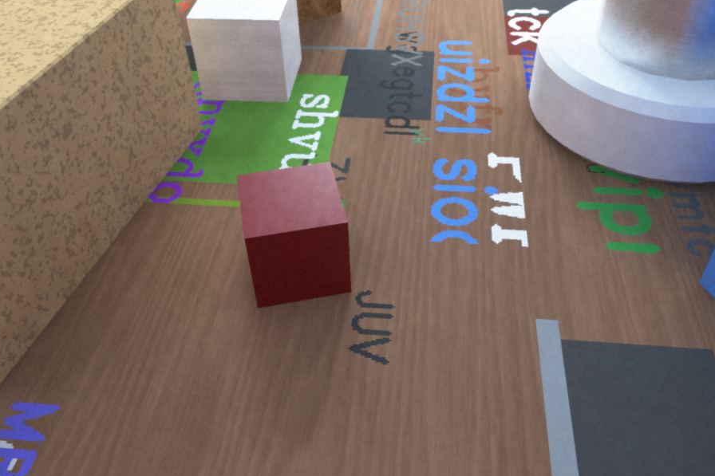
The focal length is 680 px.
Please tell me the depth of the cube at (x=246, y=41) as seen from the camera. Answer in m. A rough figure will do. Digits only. 0.3
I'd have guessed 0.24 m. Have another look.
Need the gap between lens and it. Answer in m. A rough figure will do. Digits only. 0.3
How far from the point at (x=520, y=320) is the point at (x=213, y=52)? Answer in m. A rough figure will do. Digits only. 0.18
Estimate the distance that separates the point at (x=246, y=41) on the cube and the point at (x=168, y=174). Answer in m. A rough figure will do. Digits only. 0.07
